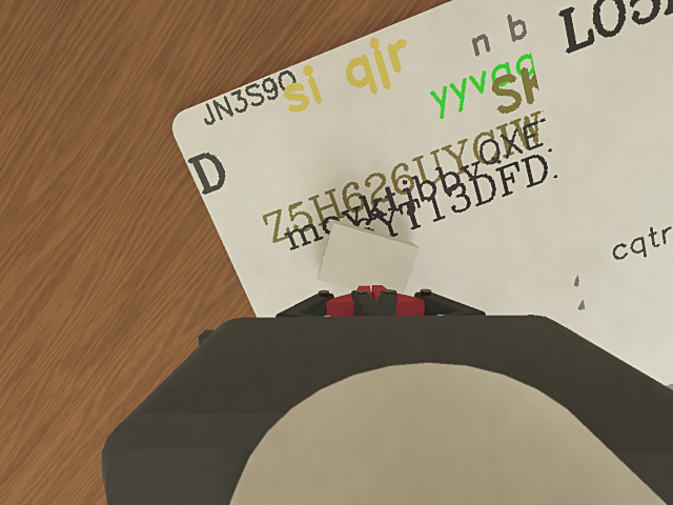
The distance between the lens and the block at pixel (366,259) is 212 mm.
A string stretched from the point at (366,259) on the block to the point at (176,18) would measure 197 mm.
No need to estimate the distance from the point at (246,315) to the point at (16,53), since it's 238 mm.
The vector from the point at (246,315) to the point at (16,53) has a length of 238 mm.
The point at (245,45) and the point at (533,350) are 240 mm apart.
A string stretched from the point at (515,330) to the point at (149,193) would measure 248 mm.
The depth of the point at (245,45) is 213 mm.
